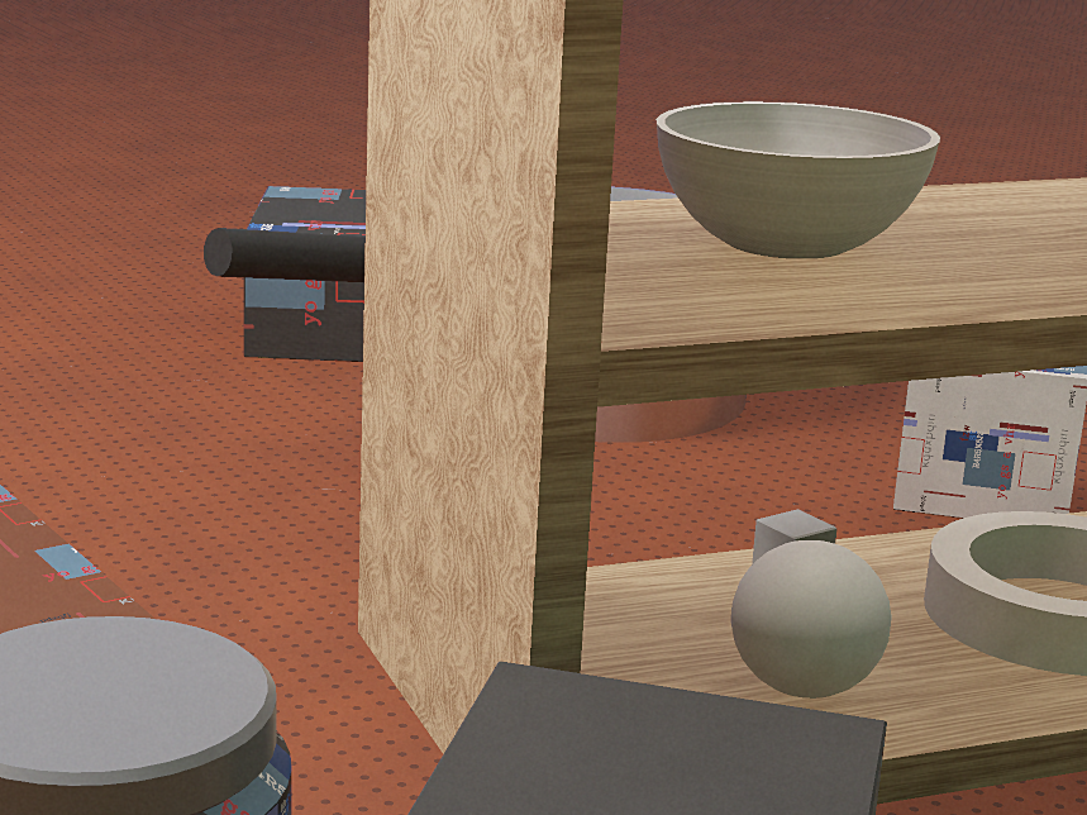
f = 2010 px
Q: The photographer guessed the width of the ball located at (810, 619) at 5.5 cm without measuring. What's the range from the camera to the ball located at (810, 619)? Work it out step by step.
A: Actual span ≈ 5.5 cm
Edge pixels: (744, 574), (876, 662)
Span in the image = √((876 − 744)² + (662 − 574)²) = 159 px
Distance from the camera = focal length × actual span / span in the image = 2010 × 5.5 / 159 = 69.5 cm
